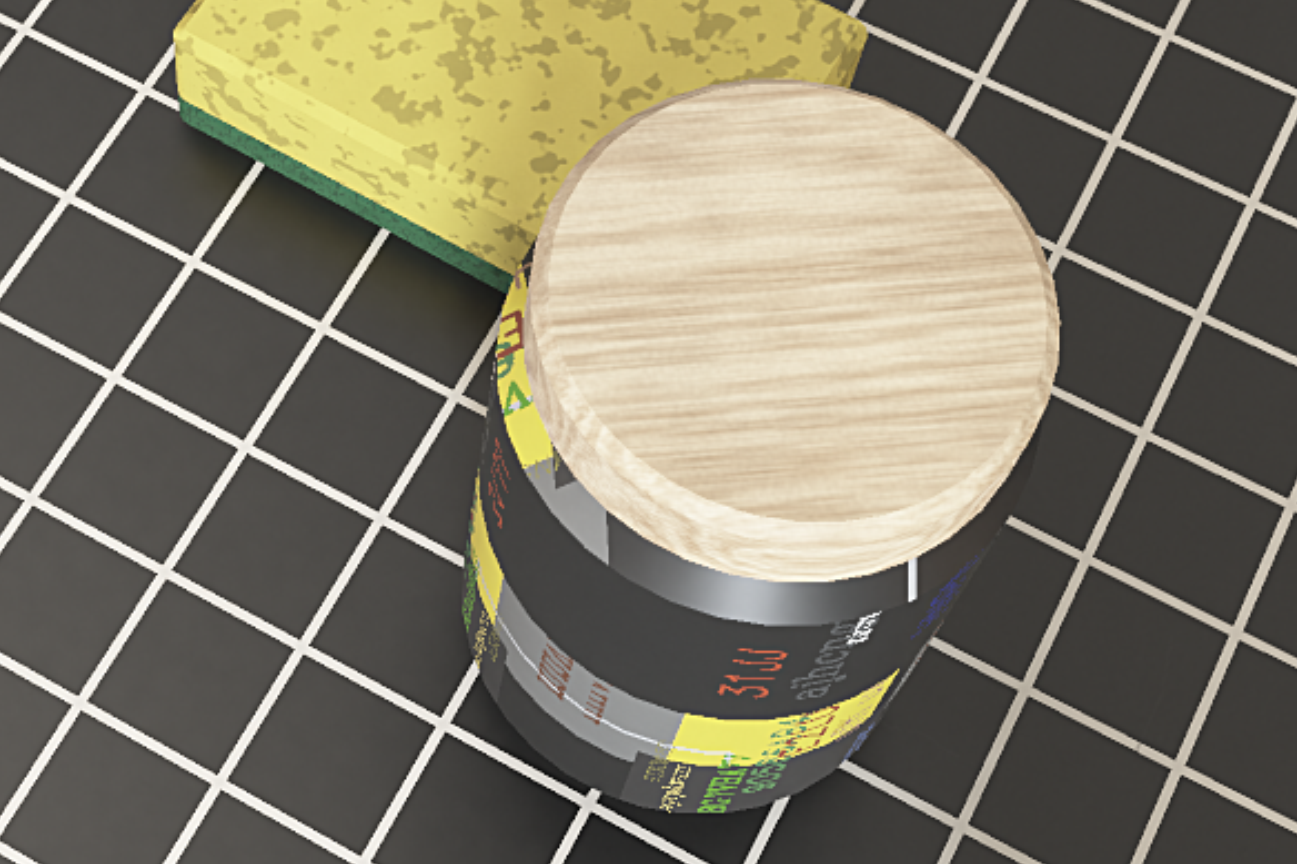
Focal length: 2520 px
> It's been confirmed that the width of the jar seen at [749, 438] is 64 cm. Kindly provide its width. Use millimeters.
That 64 cm doesn't fit this picture. I'd estimate 64 mm.
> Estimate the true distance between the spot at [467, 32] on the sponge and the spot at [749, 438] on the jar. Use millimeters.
About 134 mm
